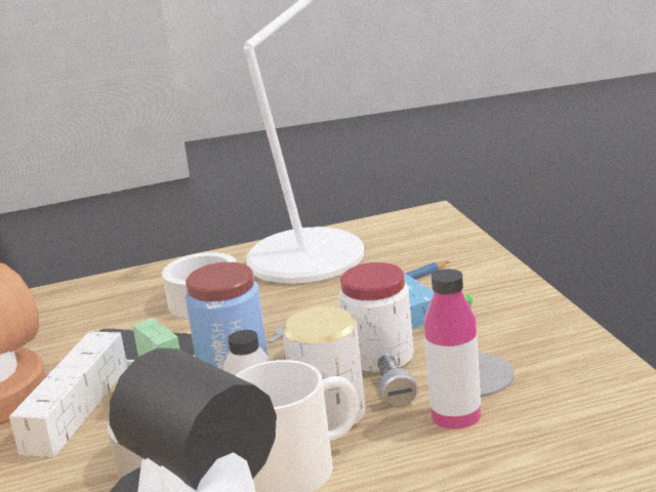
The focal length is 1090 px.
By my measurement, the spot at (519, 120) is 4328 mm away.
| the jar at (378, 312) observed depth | 1160 mm |
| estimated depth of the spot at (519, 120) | 4328 mm |
